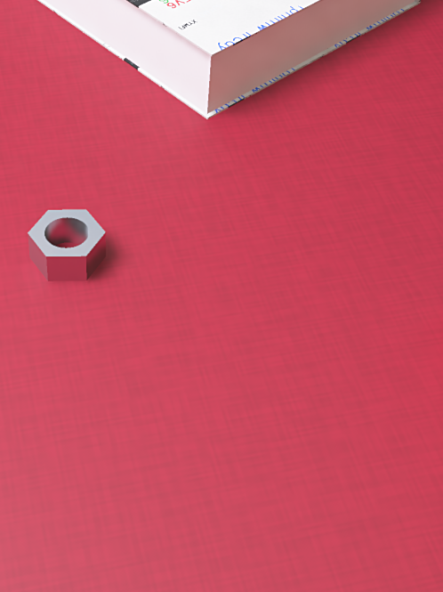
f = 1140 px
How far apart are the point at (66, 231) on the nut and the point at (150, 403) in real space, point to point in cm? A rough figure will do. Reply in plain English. The segment joining the point at (66, 231) on the nut and the point at (150, 403) has a length of 9 cm.
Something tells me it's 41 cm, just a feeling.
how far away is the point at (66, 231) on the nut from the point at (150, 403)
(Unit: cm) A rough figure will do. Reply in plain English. The vector from the point at (66, 231) on the nut to the point at (150, 403) has a length of 9 cm.
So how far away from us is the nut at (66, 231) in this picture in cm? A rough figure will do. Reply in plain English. The scene depth at the nut at (66, 231) is 44 cm.
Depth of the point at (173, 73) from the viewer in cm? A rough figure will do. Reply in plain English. The scene depth at the point at (173, 73) is 51 cm.
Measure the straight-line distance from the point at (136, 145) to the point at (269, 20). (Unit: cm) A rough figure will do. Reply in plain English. Measured in 3D, the distance from the point at (136, 145) to the point at (269, 20) is 8 cm.
